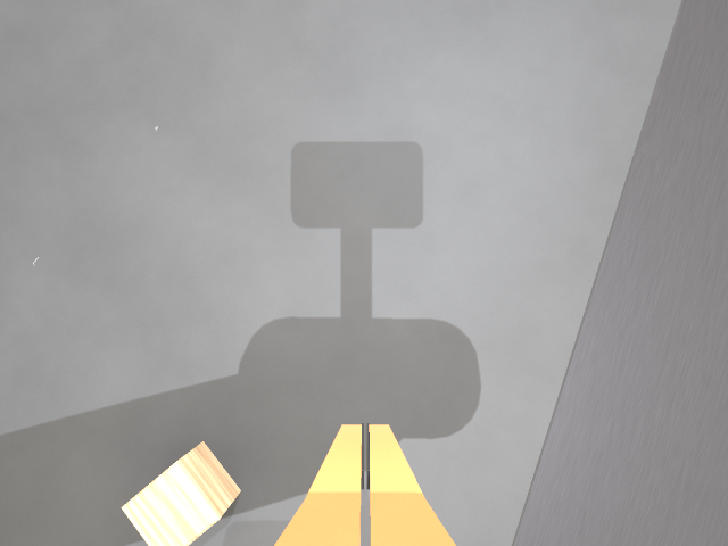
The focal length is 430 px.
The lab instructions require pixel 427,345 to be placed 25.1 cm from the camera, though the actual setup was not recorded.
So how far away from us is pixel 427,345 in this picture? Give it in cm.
21.4 cm
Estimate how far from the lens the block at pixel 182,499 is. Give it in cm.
18.3 cm
